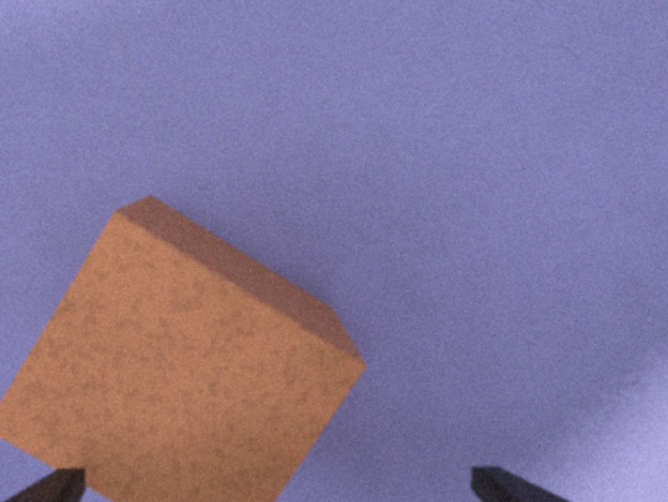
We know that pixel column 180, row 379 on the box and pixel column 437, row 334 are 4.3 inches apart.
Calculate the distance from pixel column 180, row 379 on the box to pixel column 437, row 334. I'll go with the given 4.3 inches.
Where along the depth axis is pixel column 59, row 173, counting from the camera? 8.7 inches.
